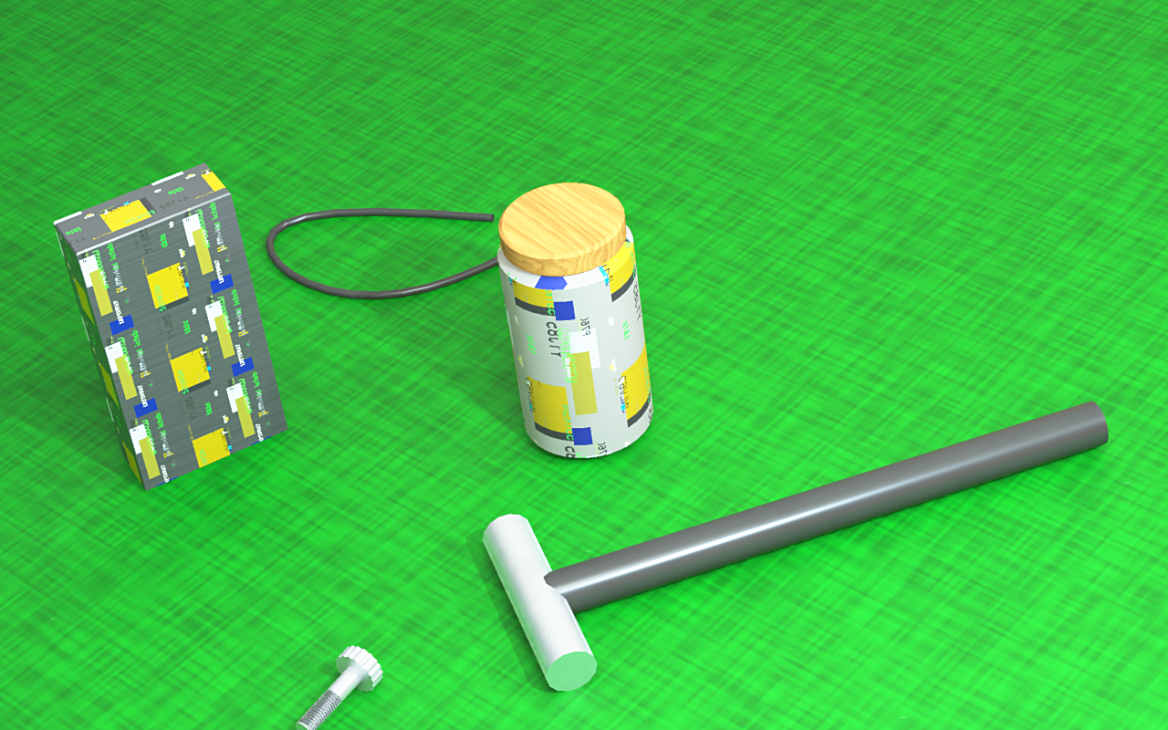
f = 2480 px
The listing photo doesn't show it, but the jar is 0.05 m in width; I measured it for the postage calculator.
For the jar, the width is 0.05 m.
